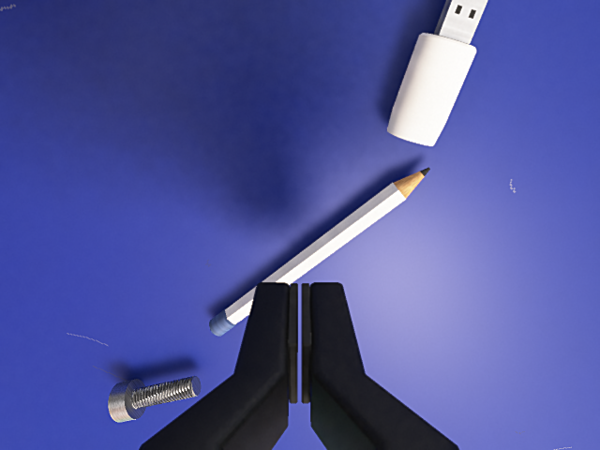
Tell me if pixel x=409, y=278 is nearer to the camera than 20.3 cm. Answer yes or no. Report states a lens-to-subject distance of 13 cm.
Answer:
yes
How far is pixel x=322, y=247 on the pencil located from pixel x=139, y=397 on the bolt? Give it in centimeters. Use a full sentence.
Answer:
A string stretched from pixel x=322, y=247 on the pencil to pixel x=139, y=397 on the bolt would measure 9.6 cm.
